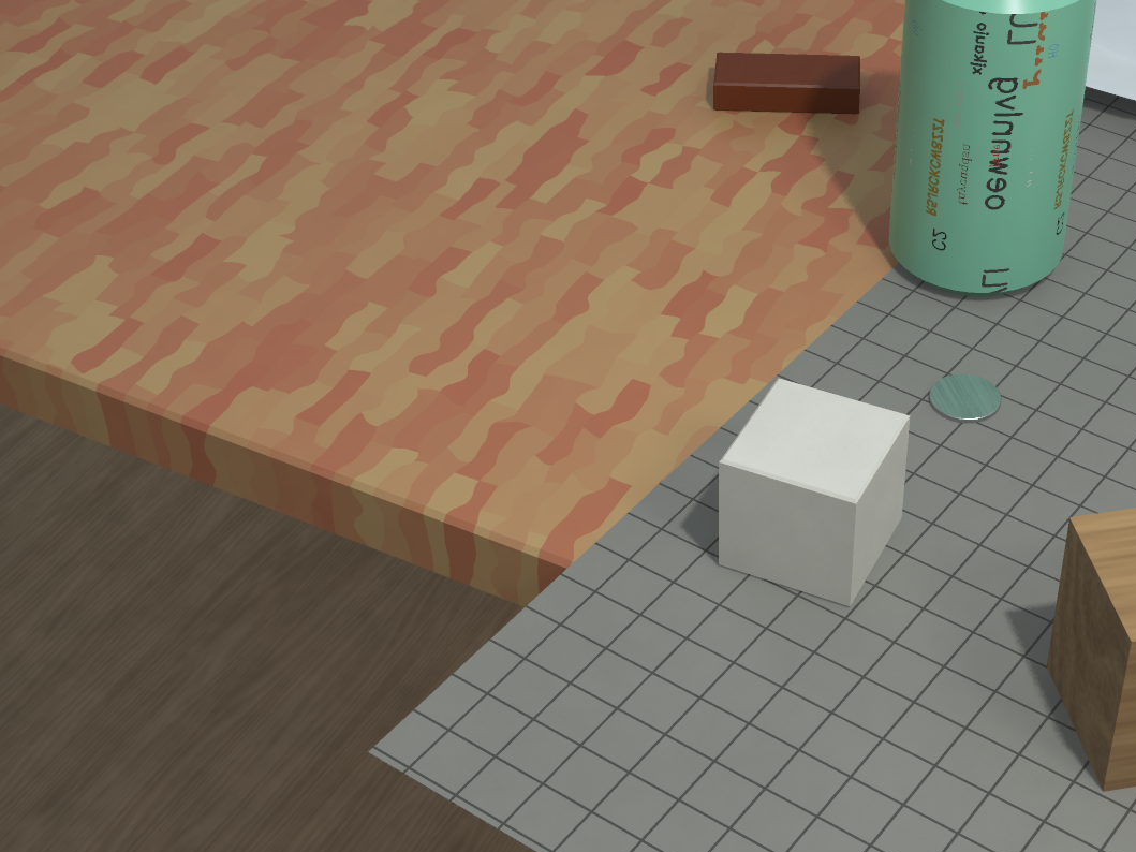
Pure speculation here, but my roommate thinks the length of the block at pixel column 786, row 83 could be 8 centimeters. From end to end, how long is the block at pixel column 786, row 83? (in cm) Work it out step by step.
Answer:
Depth ≈ 85.2 cm
Edge pixels: (714, 81), (859, 84)
Apparent span = √((859 − 714)² + (84 − 81)²) = 145 px
Focal length ≈ 2070 px
Real span = depth × apparent span ÷ focal length = 85.2 × 145 ÷ 2070 = 6.0 cm
